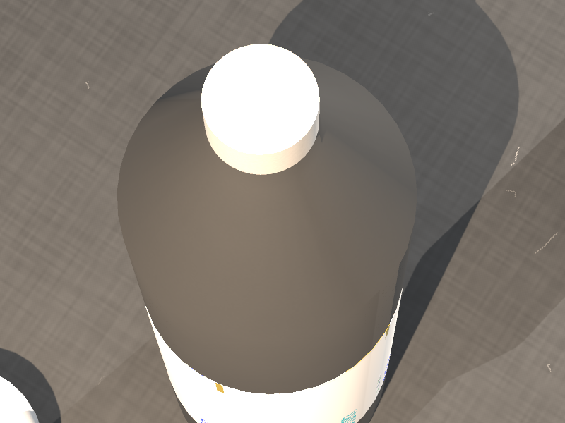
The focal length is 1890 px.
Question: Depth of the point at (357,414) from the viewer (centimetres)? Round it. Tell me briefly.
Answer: Maybe 71 centimetres.

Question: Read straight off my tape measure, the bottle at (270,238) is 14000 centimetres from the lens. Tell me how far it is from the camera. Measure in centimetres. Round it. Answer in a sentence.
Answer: 14000 centimetres can't be right. It looks like about 51 centimetres.

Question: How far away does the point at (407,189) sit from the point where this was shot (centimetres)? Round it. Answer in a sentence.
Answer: The depth is 55 centimetres.

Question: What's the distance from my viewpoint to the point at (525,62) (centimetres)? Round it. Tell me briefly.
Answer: About 81 centimetres from the camera.

